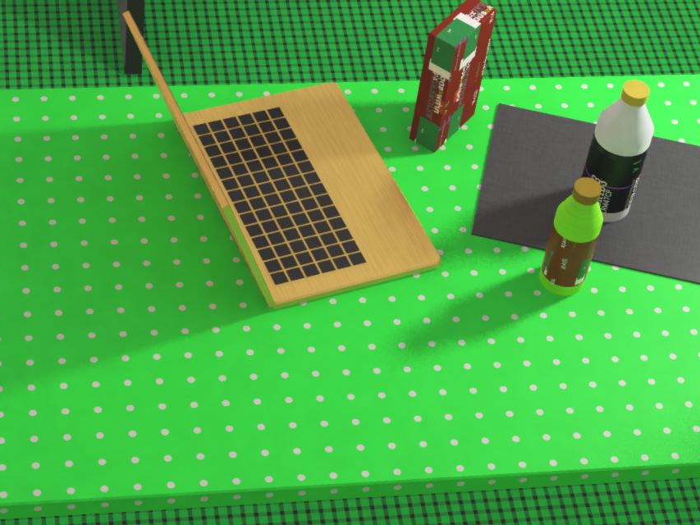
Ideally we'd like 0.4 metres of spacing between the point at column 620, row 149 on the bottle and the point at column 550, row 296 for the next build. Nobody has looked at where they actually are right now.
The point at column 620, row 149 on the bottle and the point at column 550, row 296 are 0.2 metres apart.
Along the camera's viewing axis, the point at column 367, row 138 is 2.4 metres out.
